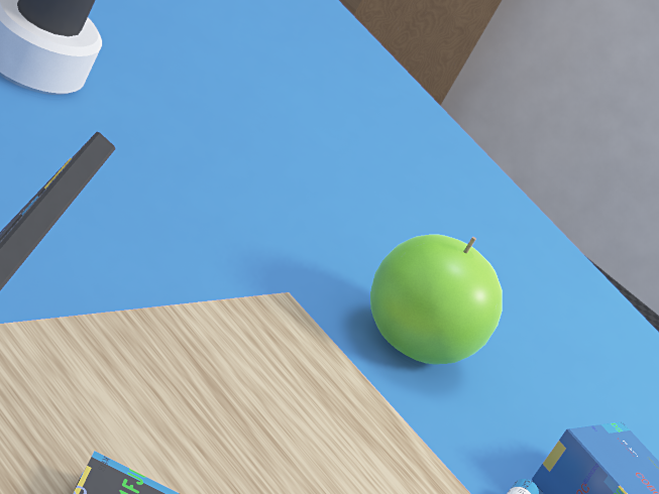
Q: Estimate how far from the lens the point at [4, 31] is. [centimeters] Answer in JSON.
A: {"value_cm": 96.6}
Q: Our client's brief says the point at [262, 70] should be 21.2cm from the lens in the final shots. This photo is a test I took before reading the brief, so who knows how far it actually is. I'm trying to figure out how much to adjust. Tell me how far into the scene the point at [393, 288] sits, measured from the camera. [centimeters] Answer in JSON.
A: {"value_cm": 90.5}
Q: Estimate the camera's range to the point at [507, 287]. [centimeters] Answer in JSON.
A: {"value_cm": 106.4}
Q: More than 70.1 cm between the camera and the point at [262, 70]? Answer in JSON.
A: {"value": true}
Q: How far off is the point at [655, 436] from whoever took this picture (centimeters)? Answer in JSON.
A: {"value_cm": 99.6}
